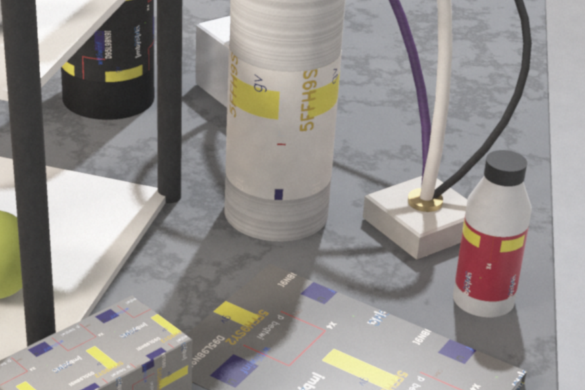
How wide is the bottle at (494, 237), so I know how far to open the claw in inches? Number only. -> 1.8
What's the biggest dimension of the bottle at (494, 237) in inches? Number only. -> 5.2
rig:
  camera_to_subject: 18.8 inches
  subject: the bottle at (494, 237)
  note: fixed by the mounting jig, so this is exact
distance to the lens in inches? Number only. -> 18.8
